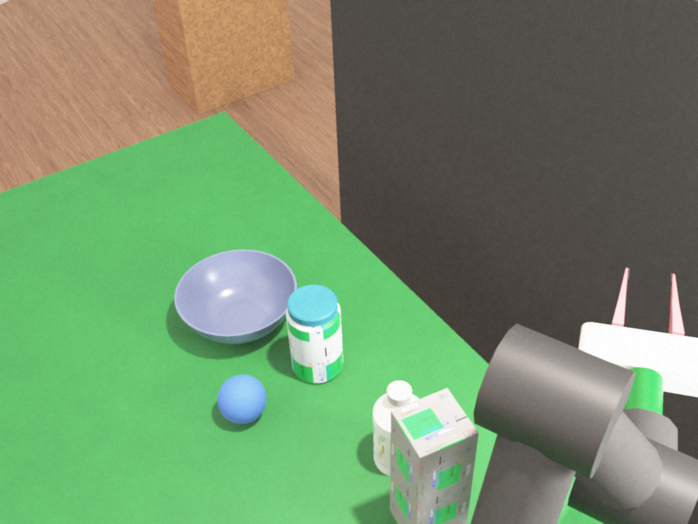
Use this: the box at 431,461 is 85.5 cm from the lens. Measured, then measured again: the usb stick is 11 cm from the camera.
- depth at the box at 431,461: 85.5 cm
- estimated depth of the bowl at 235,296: 130.4 cm
